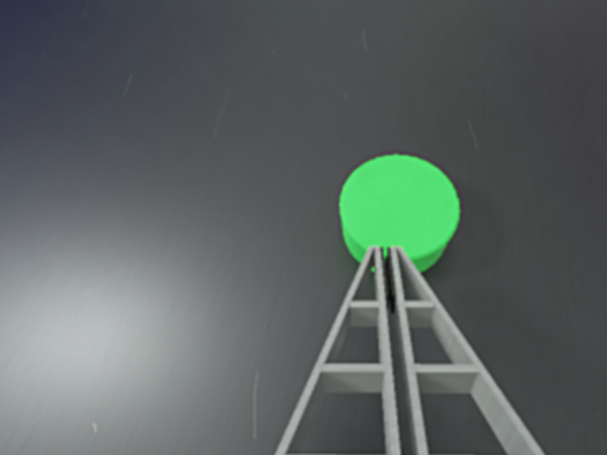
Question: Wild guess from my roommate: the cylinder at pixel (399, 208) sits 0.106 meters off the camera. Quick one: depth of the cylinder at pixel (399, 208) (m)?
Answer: It's about 0.126 meters away.

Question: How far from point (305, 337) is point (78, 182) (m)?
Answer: About 0.134 meters apart.

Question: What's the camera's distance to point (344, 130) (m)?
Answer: I'd estimate 0.173 meters.

